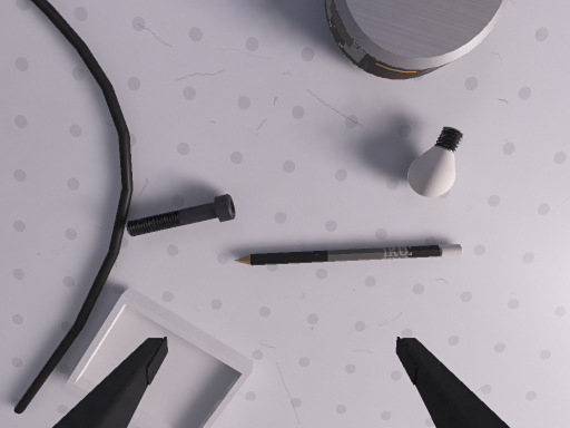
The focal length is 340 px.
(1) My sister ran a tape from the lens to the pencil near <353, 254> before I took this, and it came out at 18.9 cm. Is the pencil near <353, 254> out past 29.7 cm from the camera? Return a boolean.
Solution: False
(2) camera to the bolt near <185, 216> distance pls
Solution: 18 cm
